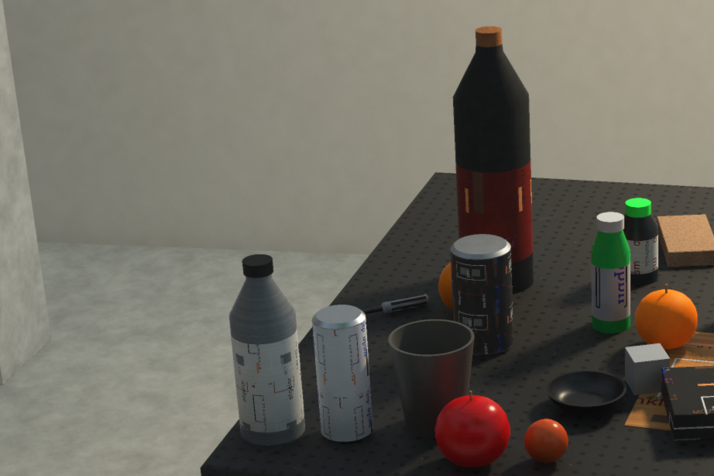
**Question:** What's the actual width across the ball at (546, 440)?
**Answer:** 0.04 metres.

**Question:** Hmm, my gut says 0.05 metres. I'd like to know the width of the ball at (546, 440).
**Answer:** 0.04 metres.

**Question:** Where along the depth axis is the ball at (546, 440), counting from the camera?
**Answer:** 1.78 metres.

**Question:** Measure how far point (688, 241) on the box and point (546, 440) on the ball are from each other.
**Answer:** 0.56 metres.

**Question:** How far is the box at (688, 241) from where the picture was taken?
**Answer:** 2.26 metres.

